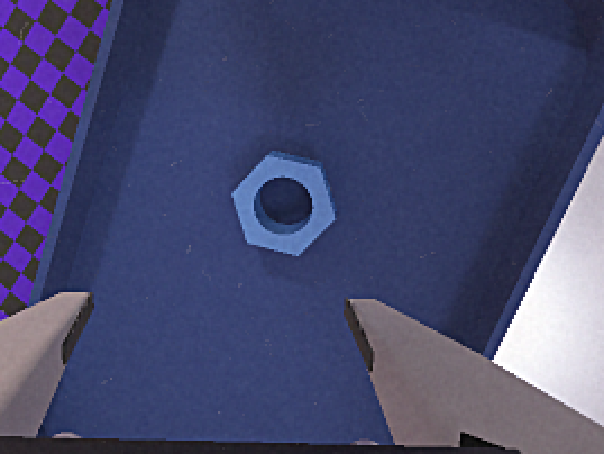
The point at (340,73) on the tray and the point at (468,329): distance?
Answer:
approx. 12.4 centimetres
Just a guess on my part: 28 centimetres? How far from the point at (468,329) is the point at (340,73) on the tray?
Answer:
approx. 12.4 centimetres
